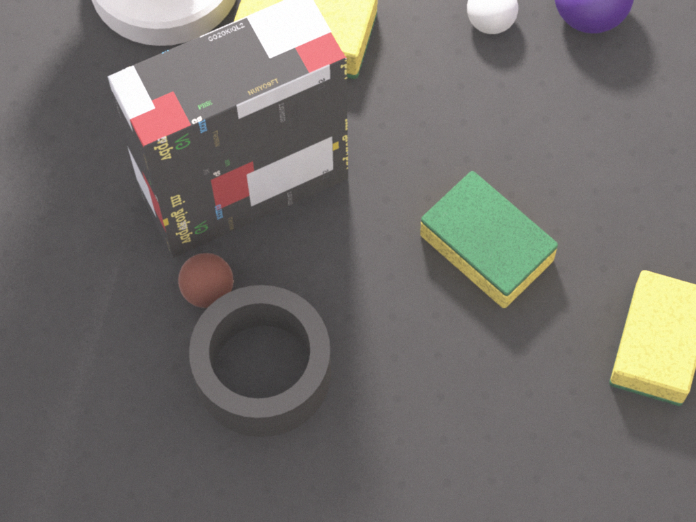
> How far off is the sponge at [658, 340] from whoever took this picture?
roughly 1234 mm
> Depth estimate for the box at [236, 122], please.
roughly 1154 mm
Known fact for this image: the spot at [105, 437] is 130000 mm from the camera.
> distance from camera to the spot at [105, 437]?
I think there's been a mix-up: it looks like 1240 mm, not 130000 mm.
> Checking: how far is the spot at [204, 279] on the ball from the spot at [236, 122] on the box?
roughly 149 mm
